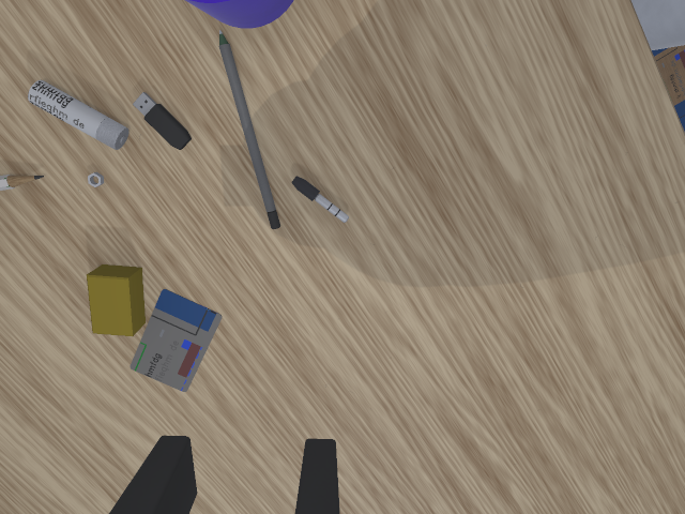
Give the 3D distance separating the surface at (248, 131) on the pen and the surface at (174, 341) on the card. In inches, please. 7.5 in
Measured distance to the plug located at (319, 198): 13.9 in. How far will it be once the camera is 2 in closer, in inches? 11.9 in
